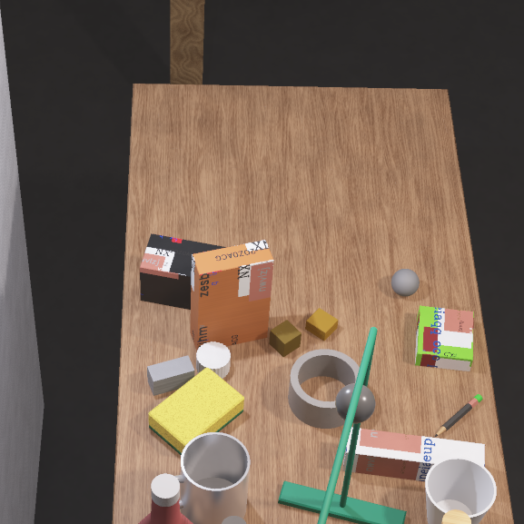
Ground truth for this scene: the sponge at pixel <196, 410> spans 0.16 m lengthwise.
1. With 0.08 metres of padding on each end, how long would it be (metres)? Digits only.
0.32
